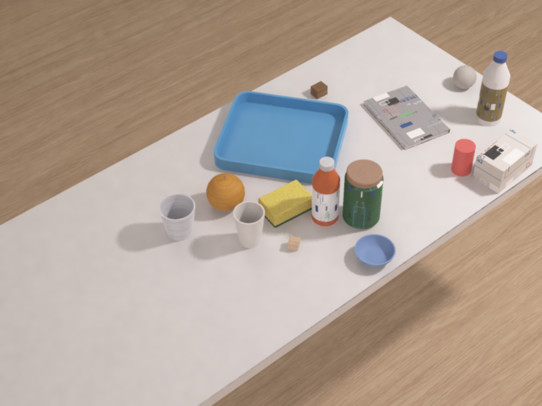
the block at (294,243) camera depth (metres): 1.97
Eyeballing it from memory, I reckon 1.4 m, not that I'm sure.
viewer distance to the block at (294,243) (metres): 1.97
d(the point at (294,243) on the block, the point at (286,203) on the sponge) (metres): 0.1
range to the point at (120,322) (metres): 1.86
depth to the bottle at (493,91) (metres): 2.16
